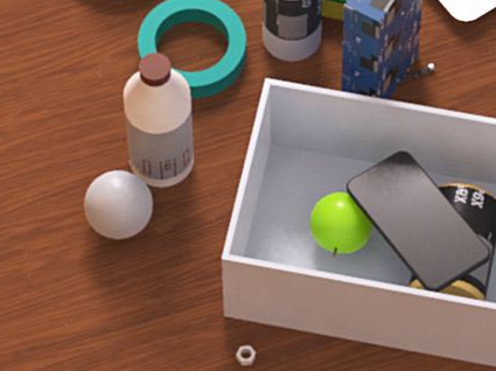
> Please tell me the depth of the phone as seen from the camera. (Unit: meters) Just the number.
2.74
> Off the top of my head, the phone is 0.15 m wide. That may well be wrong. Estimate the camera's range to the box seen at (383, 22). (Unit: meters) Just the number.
2.74
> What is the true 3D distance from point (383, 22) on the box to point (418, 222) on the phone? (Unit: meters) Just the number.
0.19
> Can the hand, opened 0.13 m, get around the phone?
yes
